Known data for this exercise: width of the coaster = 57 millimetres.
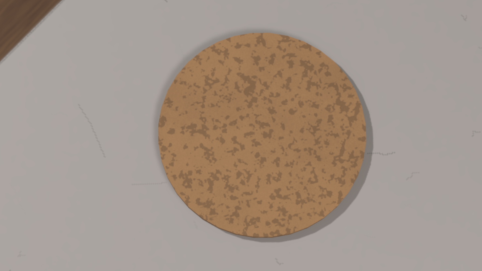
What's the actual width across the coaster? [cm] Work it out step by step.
True size = 5.7 cm (from the question)
No estimate is needed, so the answer is 5.7 cm.
